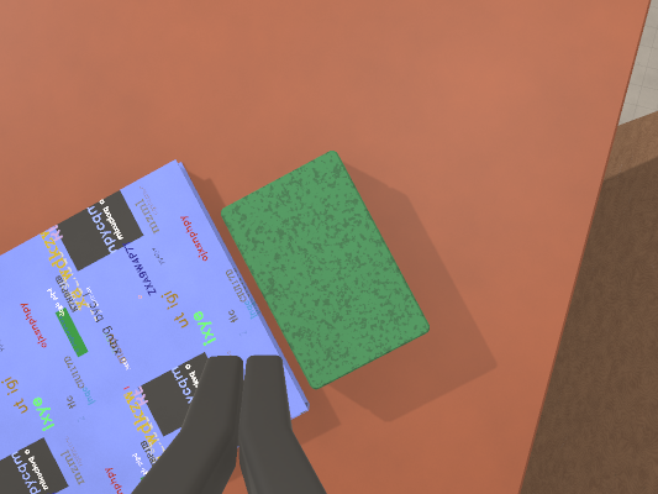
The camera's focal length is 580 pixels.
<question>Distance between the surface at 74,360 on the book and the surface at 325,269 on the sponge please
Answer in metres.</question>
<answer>0.149 metres</answer>
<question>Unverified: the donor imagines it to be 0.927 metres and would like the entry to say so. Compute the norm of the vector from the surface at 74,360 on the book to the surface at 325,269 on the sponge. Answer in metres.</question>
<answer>0.149 metres</answer>
